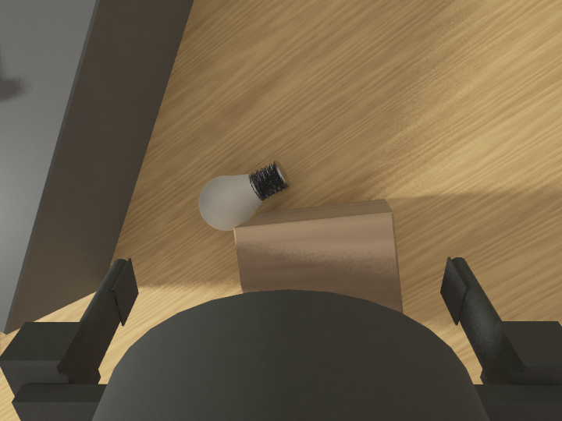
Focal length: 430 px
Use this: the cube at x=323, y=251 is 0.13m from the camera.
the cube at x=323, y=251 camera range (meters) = 0.13
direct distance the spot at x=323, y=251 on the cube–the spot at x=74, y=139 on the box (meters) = 0.09
